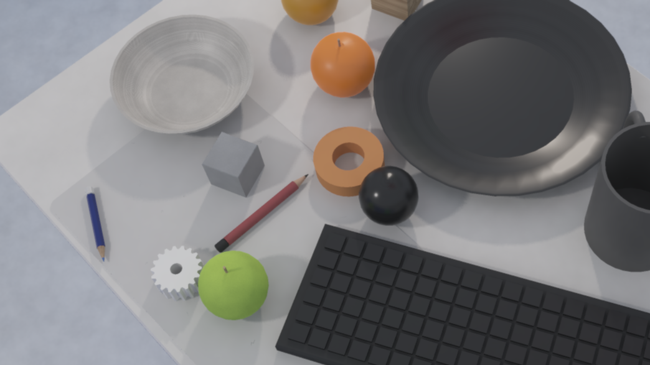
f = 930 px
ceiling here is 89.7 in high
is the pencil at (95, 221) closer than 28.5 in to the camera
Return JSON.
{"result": false}
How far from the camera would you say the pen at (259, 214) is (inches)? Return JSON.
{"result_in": 35.3}
